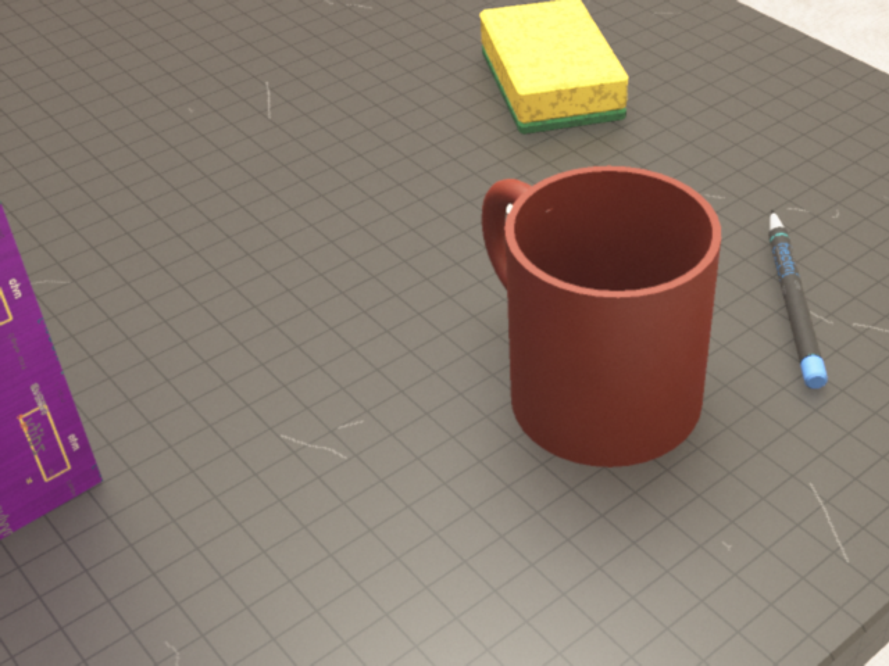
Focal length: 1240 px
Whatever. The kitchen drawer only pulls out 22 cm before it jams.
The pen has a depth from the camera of 52 cm.
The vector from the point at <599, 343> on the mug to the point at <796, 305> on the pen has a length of 13 cm.
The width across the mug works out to 7.4 cm.
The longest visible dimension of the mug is 11.2 cm.
